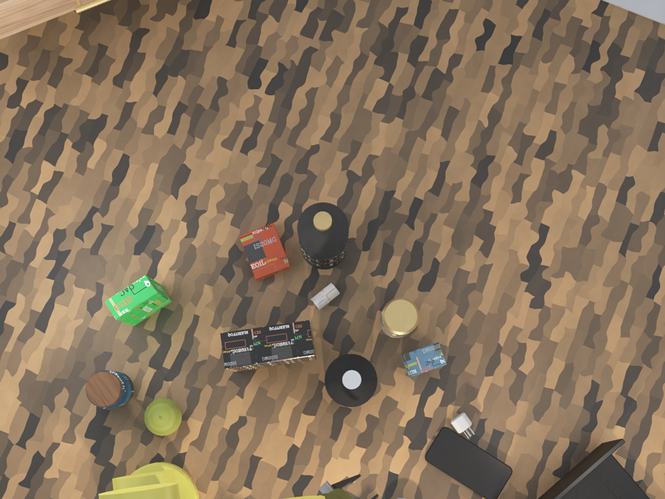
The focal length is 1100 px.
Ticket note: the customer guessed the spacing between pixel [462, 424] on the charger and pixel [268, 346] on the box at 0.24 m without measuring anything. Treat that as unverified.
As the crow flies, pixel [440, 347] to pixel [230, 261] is 0.43 m.
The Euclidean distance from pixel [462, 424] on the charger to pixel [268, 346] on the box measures 0.42 m.
